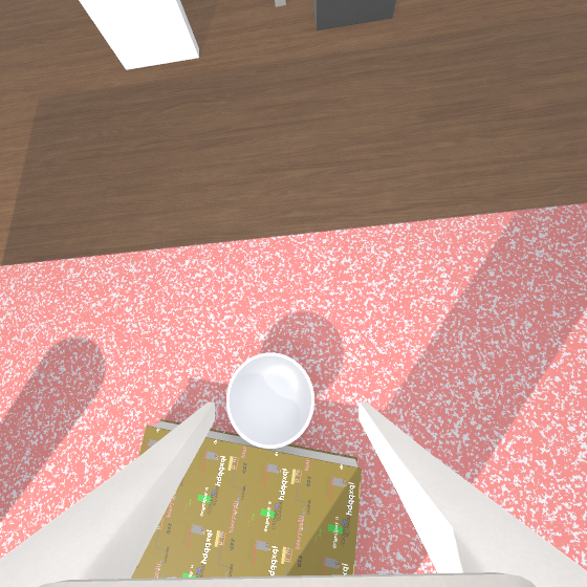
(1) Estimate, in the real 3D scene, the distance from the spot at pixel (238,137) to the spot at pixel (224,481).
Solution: 162.2 cm
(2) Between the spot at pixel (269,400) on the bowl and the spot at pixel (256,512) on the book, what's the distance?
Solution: 8.8 cm
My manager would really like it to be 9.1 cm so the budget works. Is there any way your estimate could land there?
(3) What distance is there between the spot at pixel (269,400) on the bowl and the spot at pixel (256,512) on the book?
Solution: 8.8 cm
